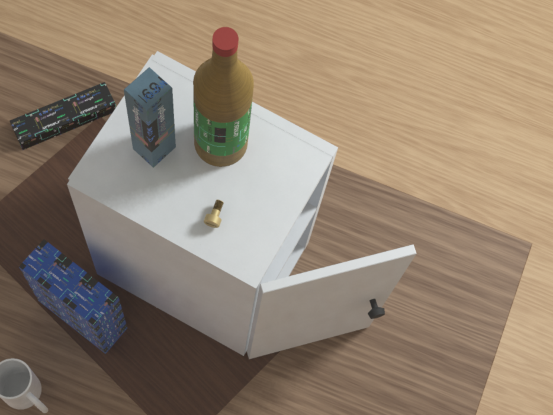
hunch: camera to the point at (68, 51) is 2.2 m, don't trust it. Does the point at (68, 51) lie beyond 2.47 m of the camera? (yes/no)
yes
